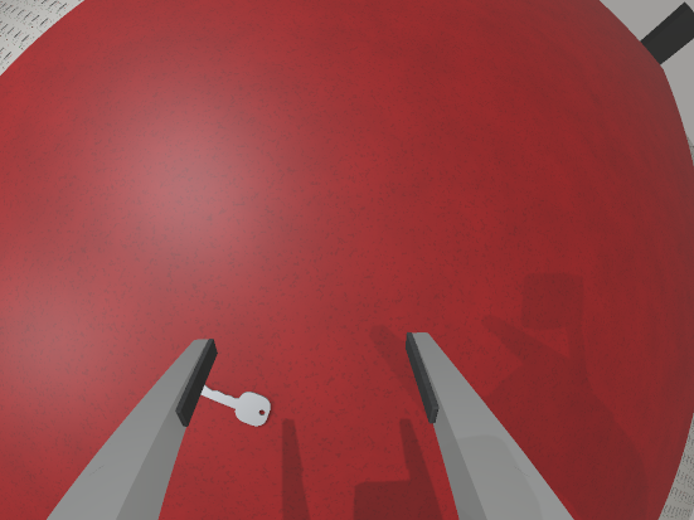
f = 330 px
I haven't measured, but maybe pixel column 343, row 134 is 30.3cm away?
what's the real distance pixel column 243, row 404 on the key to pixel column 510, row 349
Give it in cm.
roughly 21.5cm
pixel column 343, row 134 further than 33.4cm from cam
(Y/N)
N.
